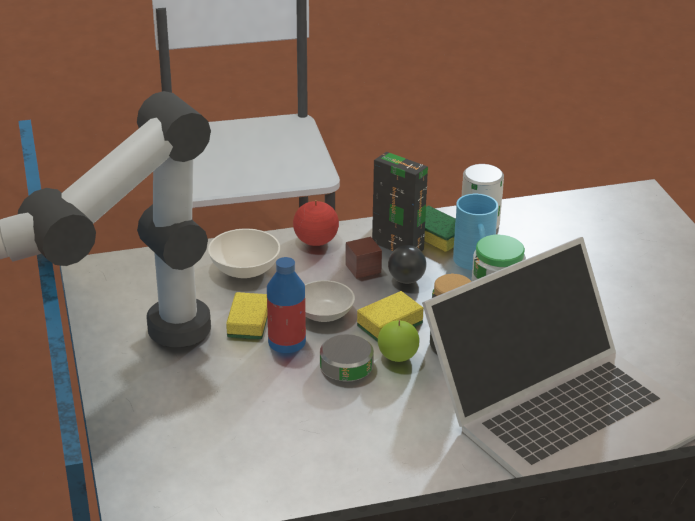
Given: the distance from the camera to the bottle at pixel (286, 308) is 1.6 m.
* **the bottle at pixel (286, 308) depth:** 1.6 m
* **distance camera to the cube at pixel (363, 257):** 1.8 m
